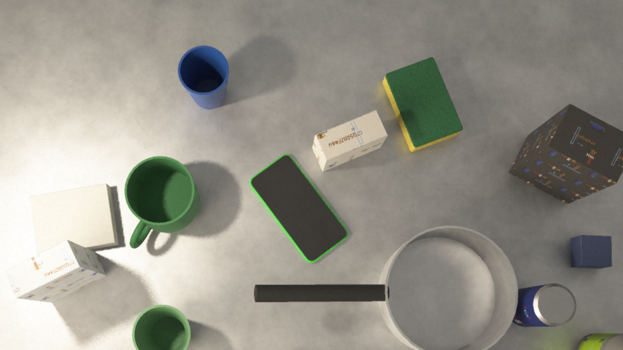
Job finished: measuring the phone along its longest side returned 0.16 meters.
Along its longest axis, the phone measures 0.16 meters.
